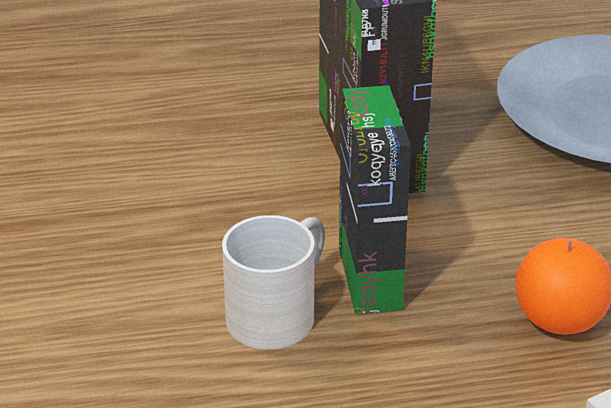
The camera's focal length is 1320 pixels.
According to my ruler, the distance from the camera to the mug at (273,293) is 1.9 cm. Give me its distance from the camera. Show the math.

1.9 cm can't be right, so I'll go by the picture.
Physical span ≈ 10.6 cm
Edges: (273, 215), (273, 348)
Span in pixels = 348 − 215 = 133 px
Distance from the camera = focal length × physical span / span in pixels = 1320 × 10.6 / 133 = 105.2 cm
